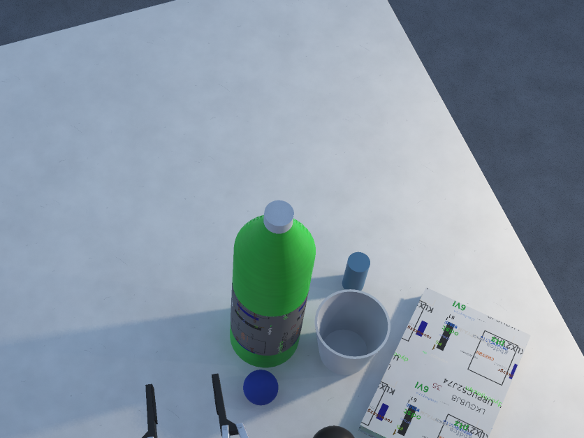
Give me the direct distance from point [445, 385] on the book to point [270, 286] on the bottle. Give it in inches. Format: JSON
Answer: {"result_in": 12.2}
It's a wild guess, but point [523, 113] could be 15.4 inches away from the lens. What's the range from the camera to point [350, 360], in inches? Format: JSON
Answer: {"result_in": 48.8}
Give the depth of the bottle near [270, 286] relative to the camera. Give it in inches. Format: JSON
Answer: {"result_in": 43.7}
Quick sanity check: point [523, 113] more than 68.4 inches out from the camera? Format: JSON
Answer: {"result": true}
